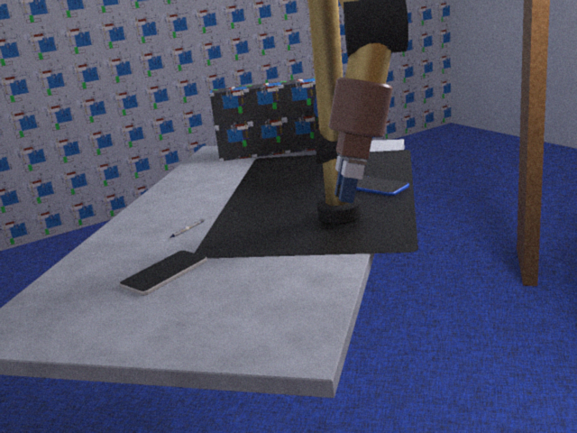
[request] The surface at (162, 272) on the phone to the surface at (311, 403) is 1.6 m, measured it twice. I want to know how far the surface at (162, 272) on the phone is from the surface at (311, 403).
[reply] 1.6 m
